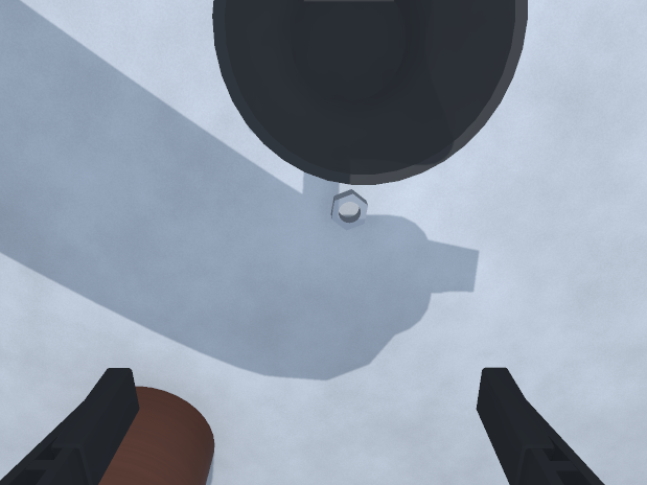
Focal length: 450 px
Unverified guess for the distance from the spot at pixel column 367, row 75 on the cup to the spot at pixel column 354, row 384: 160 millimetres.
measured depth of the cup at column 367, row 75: 195 millimetres
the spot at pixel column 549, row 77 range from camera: 200 millimetres
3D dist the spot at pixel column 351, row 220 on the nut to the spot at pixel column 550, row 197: 98 millimetres
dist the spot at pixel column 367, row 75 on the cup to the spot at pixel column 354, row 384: 169 millimetres
